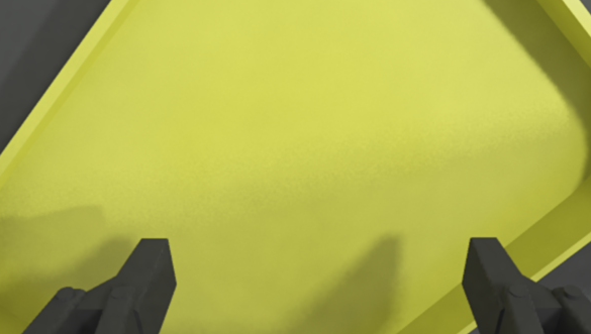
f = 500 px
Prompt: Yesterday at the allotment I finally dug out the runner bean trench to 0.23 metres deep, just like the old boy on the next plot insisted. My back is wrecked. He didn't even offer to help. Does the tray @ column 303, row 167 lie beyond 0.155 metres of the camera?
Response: yes

